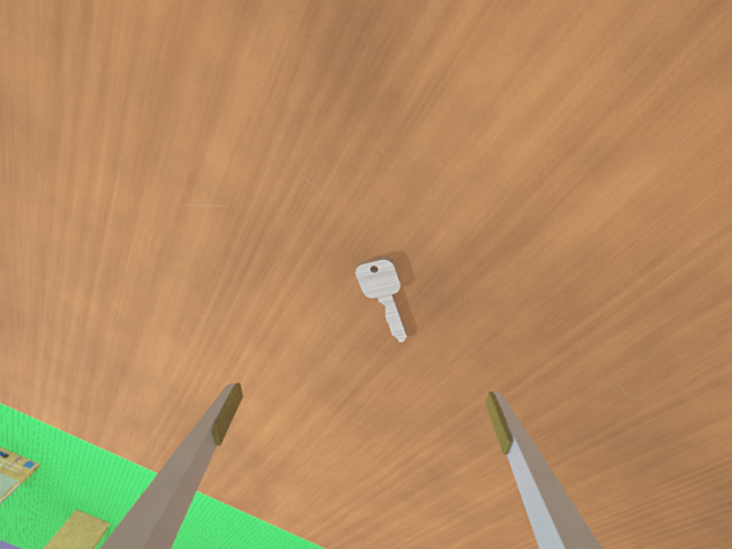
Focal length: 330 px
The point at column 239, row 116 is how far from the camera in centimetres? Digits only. 14
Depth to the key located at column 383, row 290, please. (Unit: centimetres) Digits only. 16.5
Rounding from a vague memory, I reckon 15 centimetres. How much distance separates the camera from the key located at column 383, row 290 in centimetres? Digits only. 16.5
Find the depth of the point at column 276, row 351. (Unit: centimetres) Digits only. 20.2
